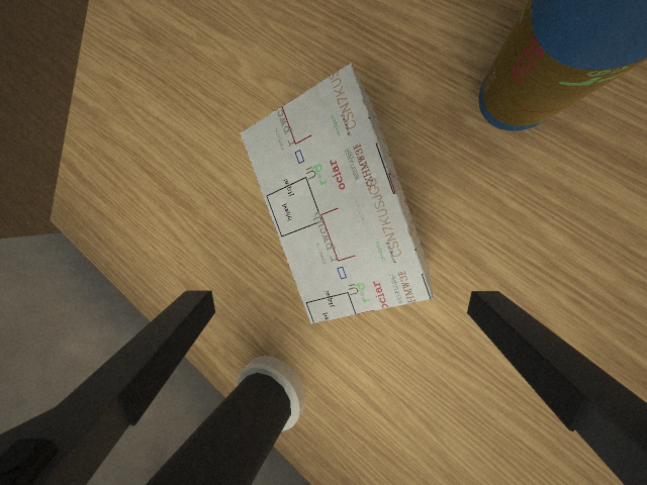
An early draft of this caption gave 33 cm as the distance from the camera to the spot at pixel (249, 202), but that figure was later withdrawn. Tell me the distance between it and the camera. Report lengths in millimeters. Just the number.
287
